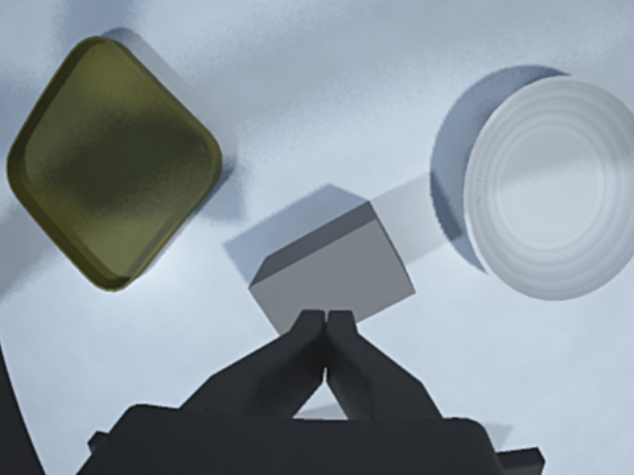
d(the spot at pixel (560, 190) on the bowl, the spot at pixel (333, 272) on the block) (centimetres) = 16.8
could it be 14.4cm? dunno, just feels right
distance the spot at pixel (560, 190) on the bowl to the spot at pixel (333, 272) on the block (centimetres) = 16.8
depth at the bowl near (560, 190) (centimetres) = 25.1
